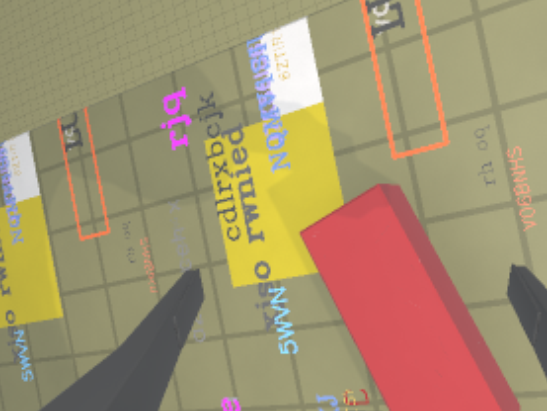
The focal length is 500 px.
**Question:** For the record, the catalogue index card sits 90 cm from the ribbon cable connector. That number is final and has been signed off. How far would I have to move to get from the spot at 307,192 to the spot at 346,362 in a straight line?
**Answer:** 10 cm

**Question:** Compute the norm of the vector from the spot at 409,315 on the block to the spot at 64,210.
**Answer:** 28 cm

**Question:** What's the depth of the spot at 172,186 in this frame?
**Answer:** 34 cm

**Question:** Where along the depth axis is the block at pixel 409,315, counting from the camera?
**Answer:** 22 cm

